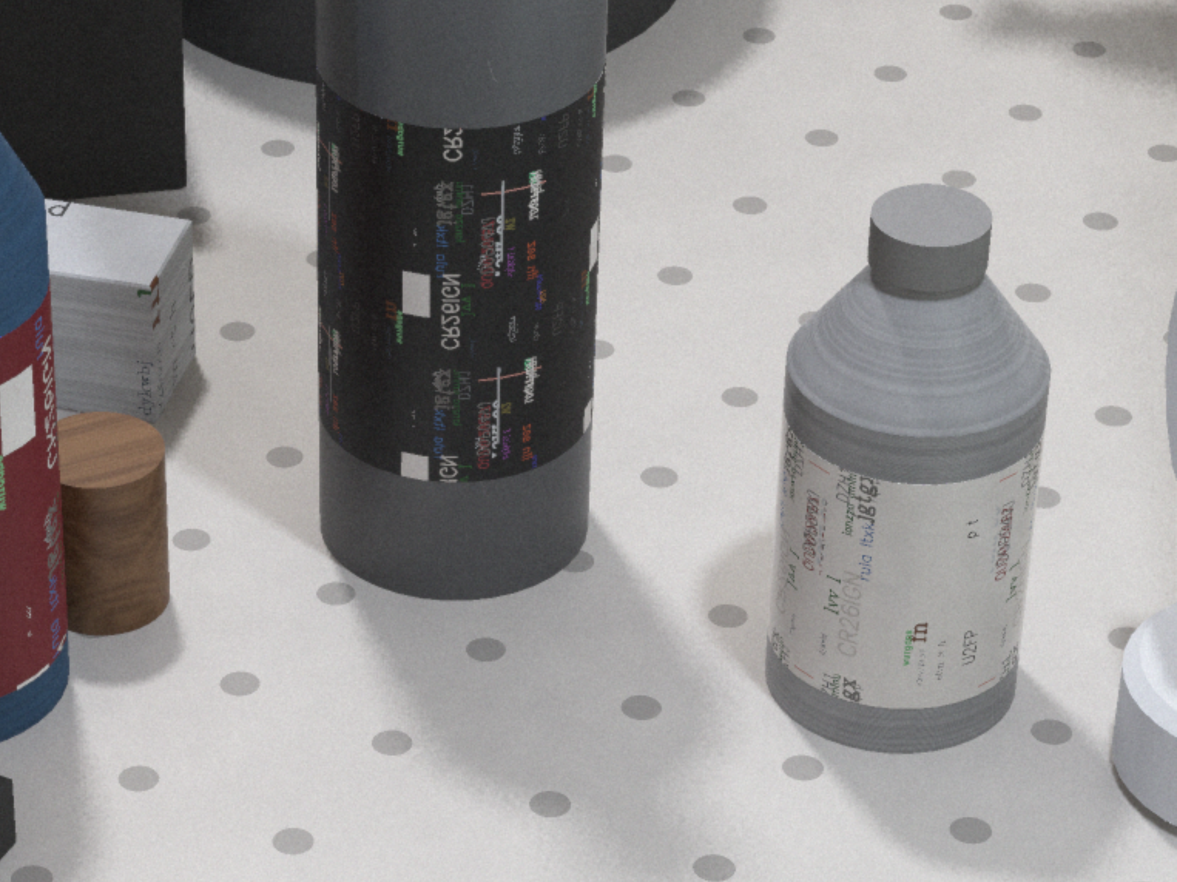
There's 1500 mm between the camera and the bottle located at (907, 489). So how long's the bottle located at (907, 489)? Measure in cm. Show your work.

Distance from the camera ≈ 150.0 cm (as stated)
Opposite edges: (878, 752), (937, 186)
Apparent size = √((937 − 878)² + (752 − 186)²) = 569 px
Focal length ≈ 4400 px
True size = distance from the camera × apparent size ÷ focal length = 150.0 × 569 ÷ 4400 = 19.4 cm
